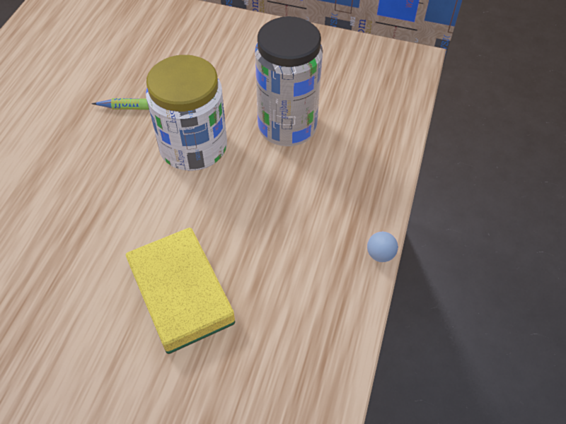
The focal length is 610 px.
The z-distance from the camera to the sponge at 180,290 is 61 centimetres.
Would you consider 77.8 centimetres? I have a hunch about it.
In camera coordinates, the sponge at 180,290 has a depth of 61 centimetres.
